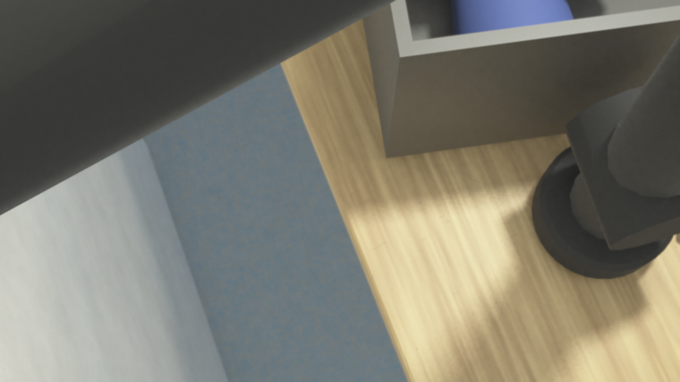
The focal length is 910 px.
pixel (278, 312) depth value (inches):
60.6
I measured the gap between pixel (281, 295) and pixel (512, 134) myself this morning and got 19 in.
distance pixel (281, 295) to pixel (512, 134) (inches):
19
